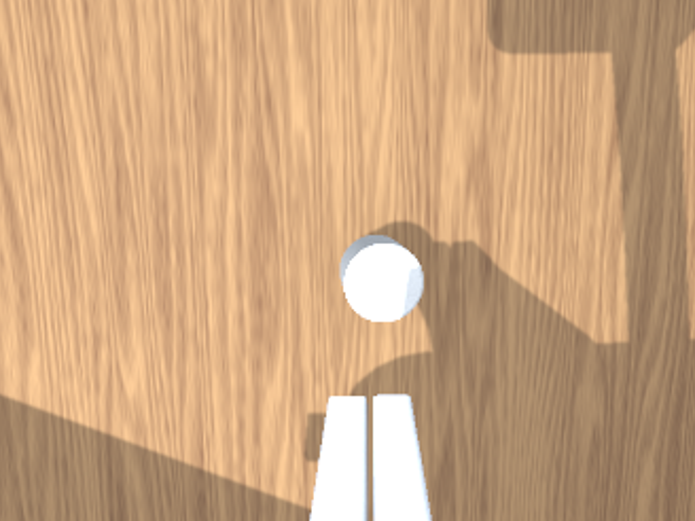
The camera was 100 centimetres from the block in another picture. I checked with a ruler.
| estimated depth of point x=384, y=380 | 23 centimetres |
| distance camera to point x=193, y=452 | 23 centimetres |
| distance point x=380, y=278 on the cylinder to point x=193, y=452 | 10 centimetres |
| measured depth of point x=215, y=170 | 22 centimetres |
